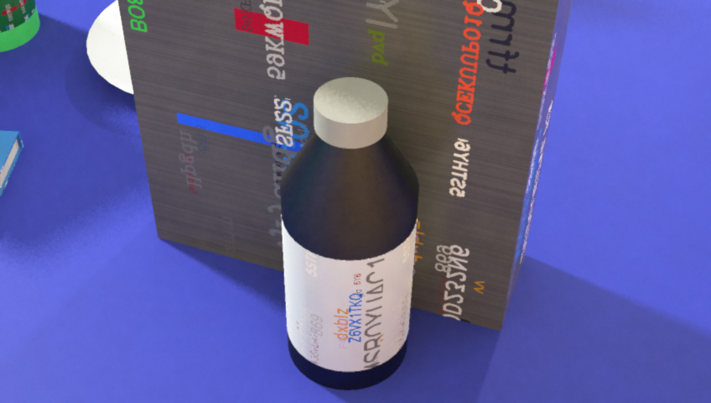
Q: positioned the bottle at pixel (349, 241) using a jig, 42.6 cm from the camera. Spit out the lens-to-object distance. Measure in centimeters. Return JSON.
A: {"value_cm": 42.6}
